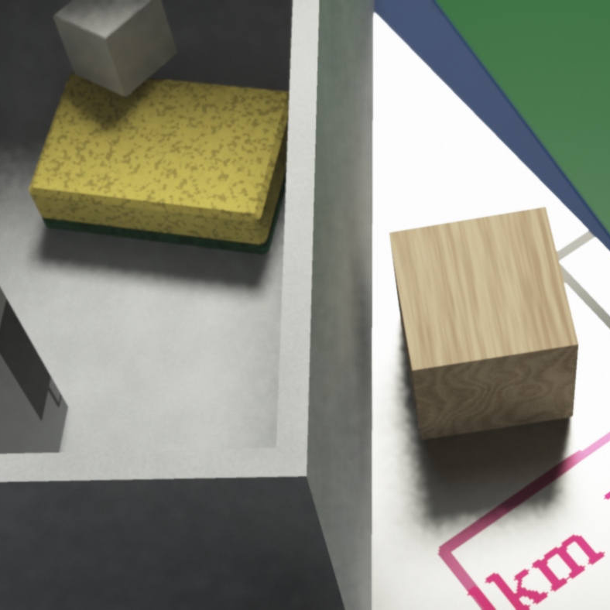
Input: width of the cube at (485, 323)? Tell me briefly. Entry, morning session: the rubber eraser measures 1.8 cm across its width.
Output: The cube at (485, 323): about 5.1 cm.
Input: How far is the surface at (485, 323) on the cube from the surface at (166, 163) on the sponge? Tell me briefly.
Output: Around 13.7 cm.
